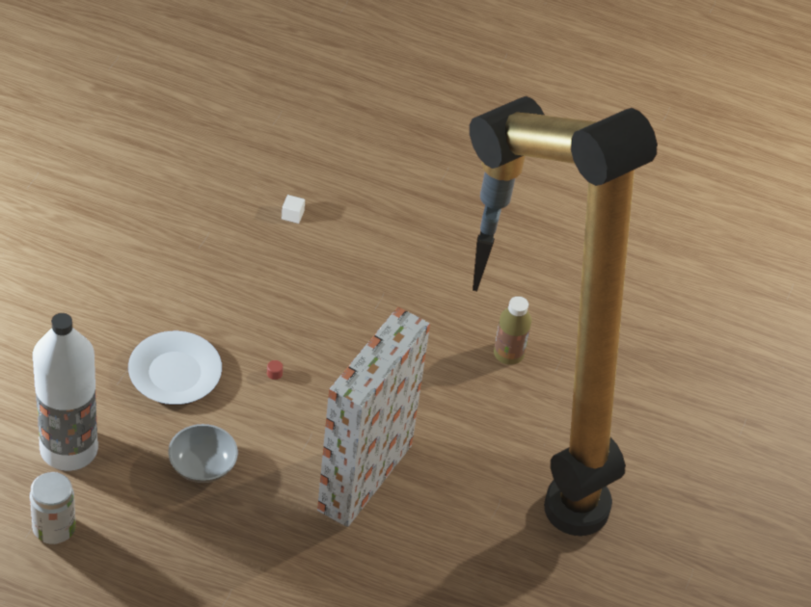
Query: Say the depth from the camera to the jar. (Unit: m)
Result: approximately 3.2 m
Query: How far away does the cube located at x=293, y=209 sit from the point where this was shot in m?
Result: approximately 3.7 m
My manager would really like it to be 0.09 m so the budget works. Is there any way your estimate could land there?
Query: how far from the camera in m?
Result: approximately 3.7 m
